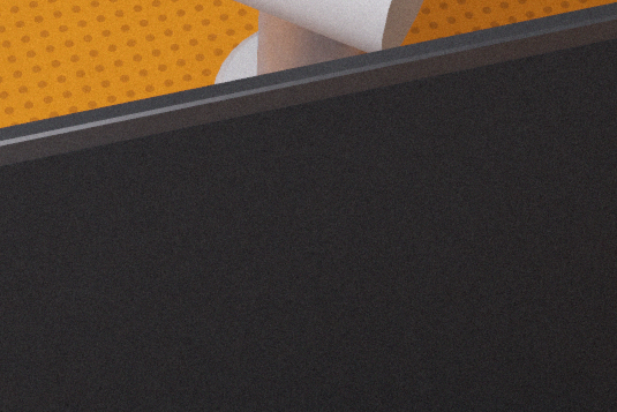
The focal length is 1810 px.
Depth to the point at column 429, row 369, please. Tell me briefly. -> 674 mm.
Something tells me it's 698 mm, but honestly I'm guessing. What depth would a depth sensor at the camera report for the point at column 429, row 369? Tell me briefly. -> Roughly 674 mm.
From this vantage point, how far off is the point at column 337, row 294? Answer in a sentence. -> It's roughly 631 mm from the lens.
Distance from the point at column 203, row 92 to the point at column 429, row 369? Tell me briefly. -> Somewhere around 168 mm.
